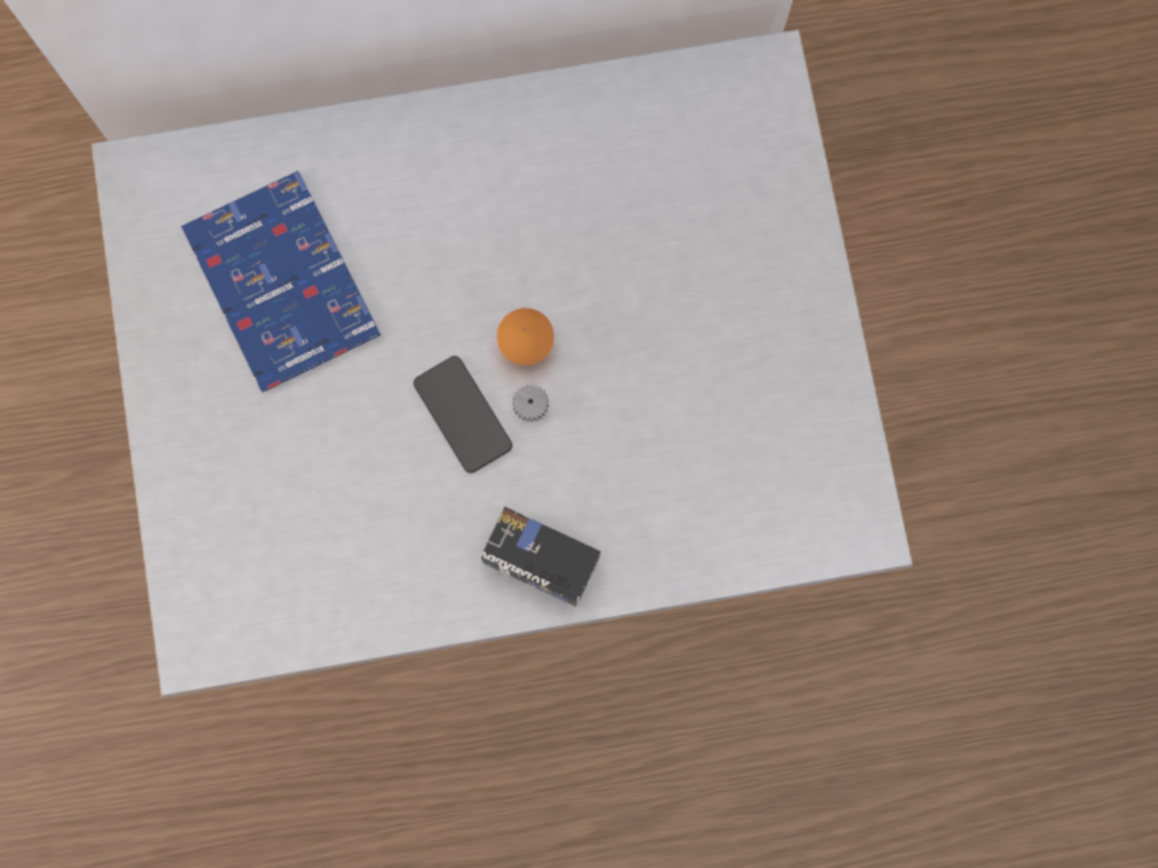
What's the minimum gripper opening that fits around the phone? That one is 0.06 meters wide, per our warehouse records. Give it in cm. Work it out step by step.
Physical span = 6.0 cm (your figure)
Answer: 6.0 cm
